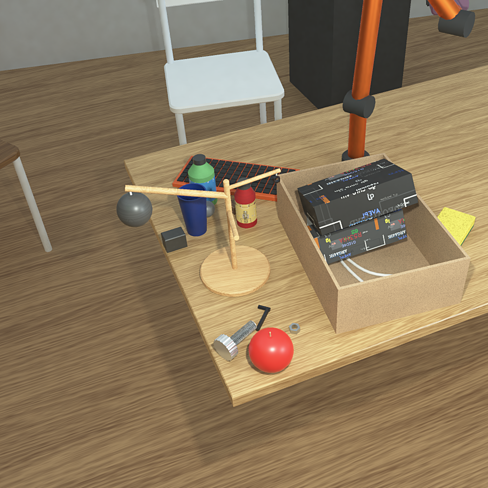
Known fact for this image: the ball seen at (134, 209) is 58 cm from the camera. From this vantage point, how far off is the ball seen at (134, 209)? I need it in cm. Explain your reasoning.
Distance = 58.0 cm (your figure)
There's nothing to calculate: the depth is 58.0 cm.
